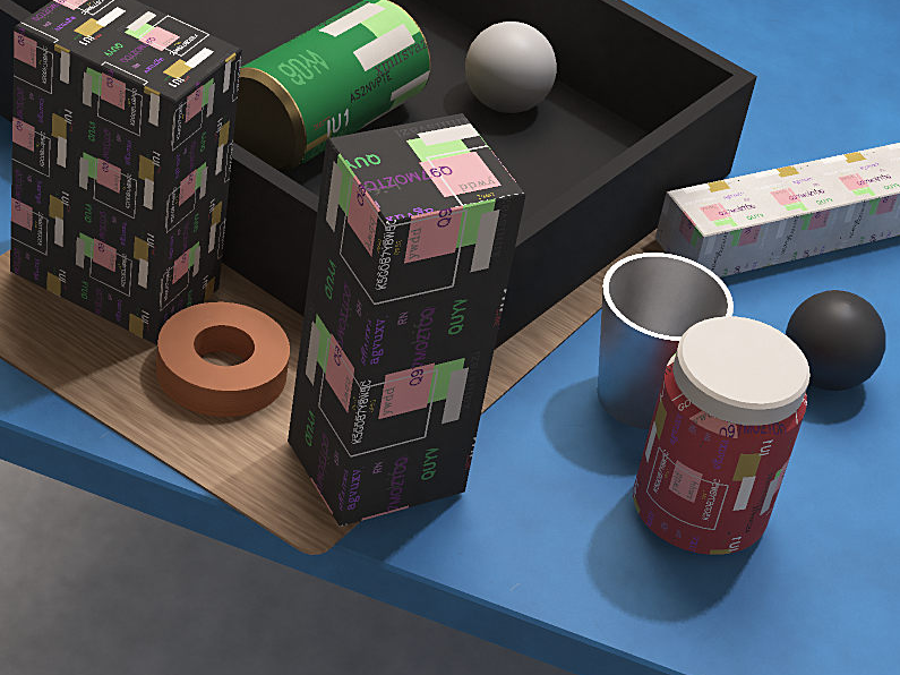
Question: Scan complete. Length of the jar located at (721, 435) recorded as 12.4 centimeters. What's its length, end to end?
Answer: 12.4 centimeters

